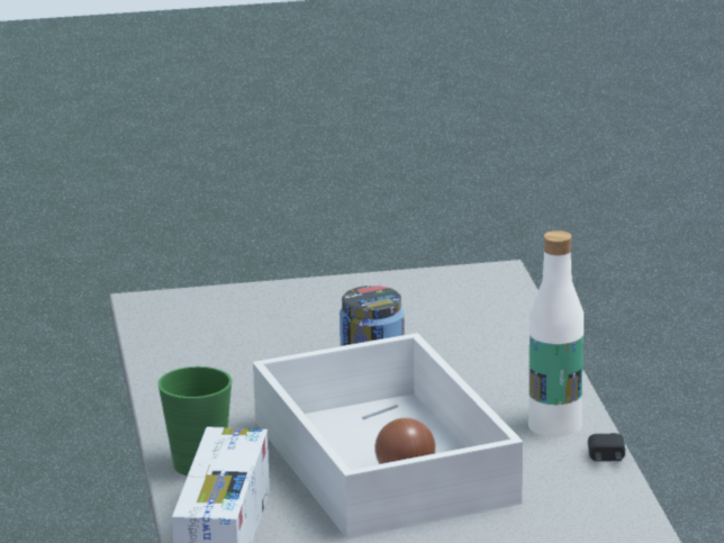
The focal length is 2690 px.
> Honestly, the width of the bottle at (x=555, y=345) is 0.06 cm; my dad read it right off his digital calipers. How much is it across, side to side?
Roughly 0.06 meters. The 0.06 cm figure must have the wrong number or unit.
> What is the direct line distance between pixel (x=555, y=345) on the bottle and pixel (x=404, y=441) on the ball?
Looks like 0.21 meters.
